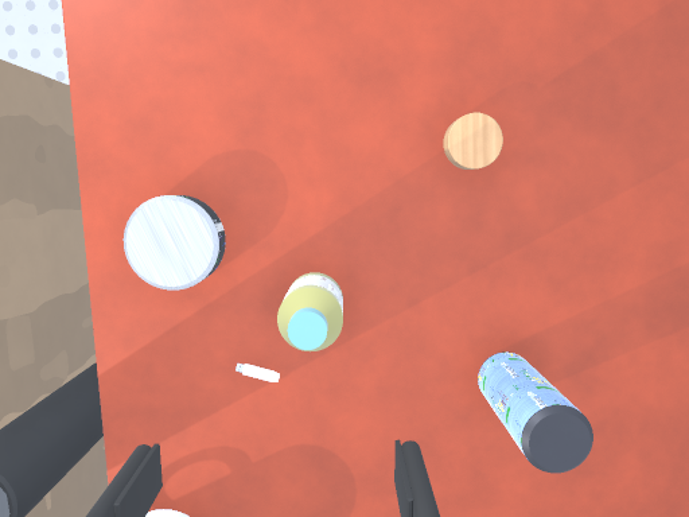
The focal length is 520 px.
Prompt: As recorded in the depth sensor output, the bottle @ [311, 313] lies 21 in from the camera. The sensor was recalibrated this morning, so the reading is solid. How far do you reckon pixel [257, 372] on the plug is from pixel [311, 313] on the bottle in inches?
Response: 7.8 in

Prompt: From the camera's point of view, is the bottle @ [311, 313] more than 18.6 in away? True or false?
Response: true

